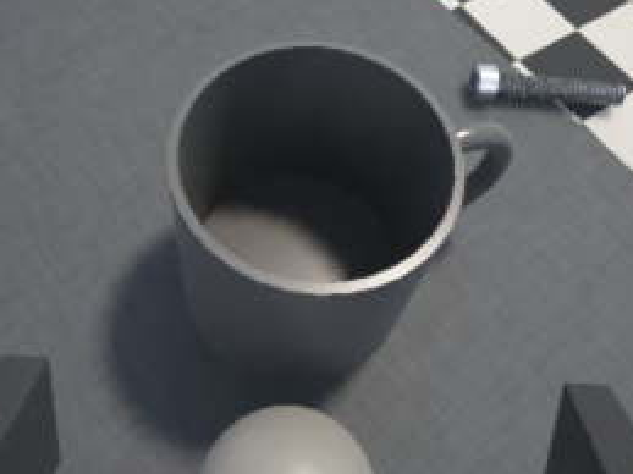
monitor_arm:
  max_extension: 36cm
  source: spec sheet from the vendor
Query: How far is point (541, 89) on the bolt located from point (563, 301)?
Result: 10.5cm
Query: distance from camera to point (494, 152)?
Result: 24.2cm
